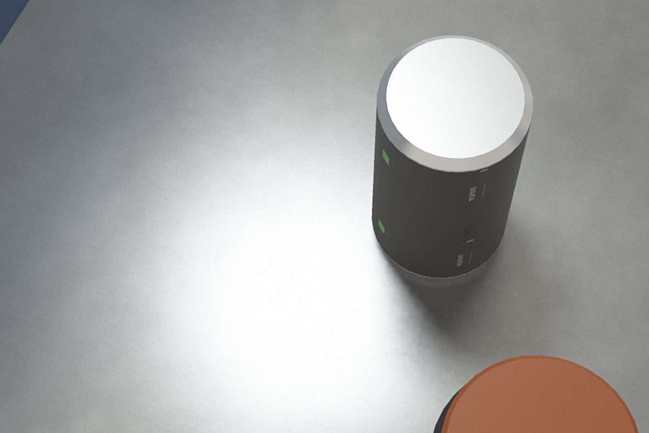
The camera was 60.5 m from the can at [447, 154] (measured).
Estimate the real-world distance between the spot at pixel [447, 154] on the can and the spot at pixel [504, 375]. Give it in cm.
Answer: About 9.4 centimeters.
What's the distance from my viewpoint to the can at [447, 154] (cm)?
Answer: I think there's been a mix-up: it looks like 60.5 centimeters, not 60.5 m.
